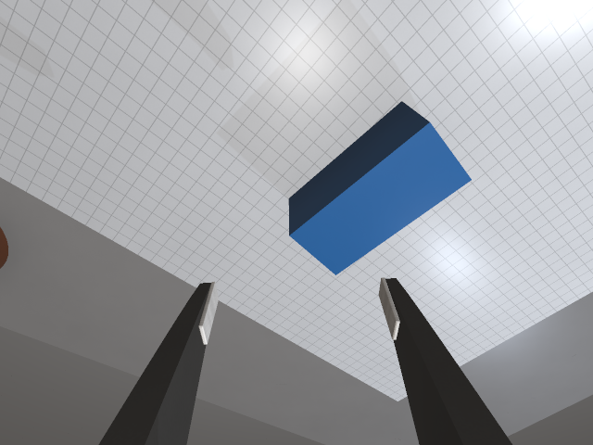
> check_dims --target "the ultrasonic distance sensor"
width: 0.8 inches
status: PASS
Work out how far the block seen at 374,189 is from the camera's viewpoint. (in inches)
7.4 inches
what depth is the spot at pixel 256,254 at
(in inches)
10.7 inches
